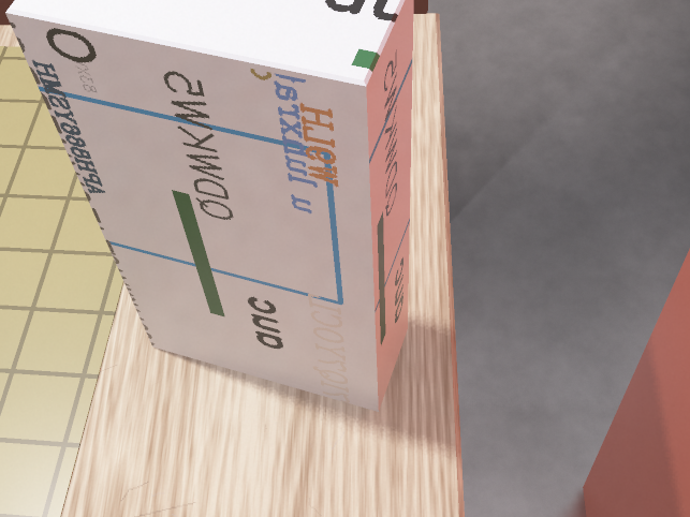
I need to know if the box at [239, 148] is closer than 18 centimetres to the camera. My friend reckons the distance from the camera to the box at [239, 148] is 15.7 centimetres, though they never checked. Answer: No.
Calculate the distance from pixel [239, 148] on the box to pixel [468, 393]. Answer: About 85 centimetres.
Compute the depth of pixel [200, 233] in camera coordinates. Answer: About 27.5 centimetres.
